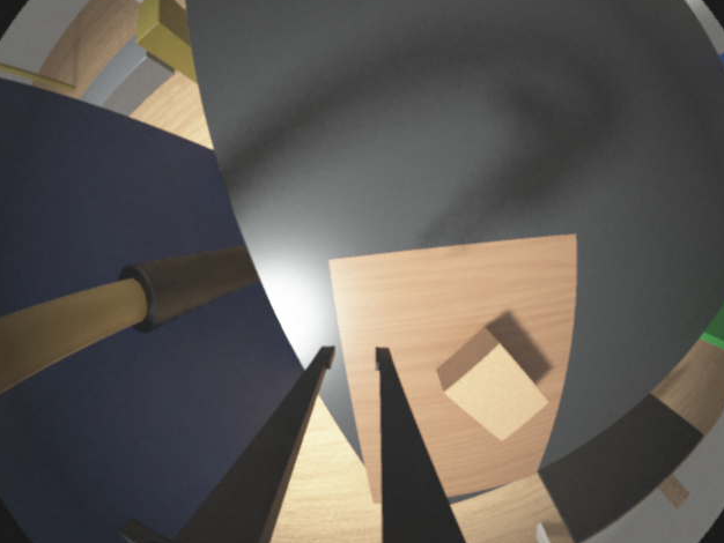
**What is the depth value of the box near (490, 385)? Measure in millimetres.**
204 mm

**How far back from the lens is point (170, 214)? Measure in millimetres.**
544 mm

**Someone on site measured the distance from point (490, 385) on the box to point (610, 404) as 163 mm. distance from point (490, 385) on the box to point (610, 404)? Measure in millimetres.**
163 mm

